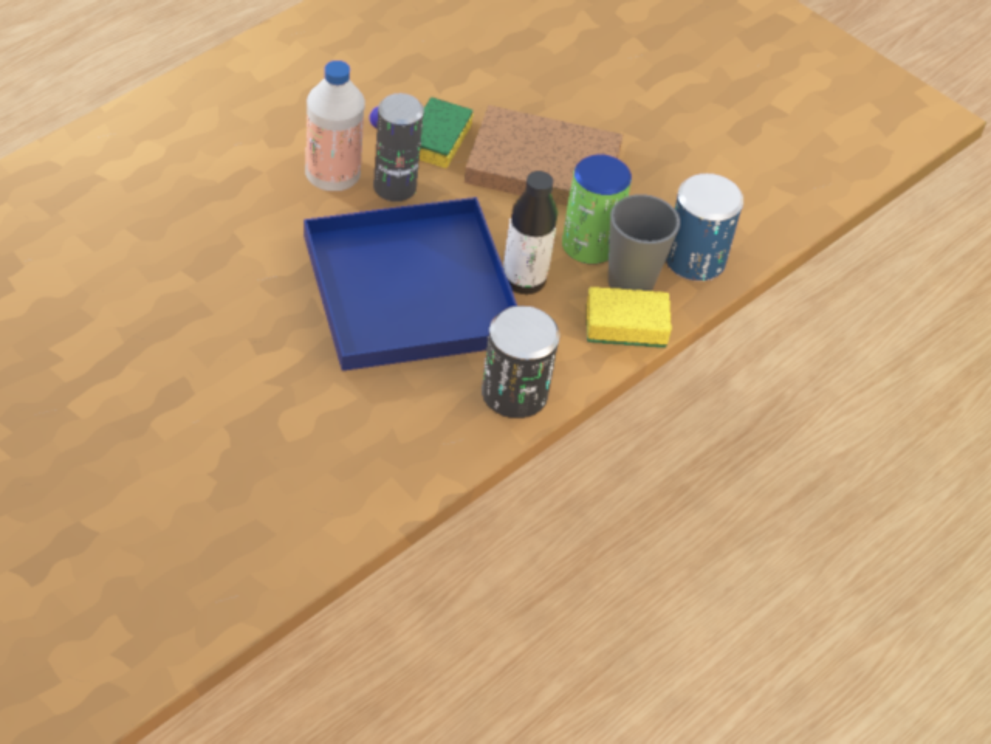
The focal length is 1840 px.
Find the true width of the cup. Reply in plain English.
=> Maybe 0.07 m.
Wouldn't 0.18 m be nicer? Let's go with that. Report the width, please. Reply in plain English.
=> About 0.07 m.
